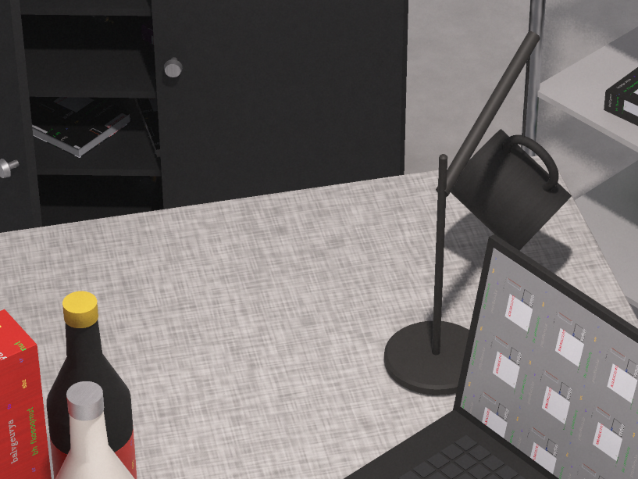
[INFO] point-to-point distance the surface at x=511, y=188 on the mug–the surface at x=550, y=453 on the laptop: 1 ft
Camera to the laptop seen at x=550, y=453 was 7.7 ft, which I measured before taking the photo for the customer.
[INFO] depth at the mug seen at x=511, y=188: 8.3 ft
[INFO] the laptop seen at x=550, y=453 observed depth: 7.7 ft
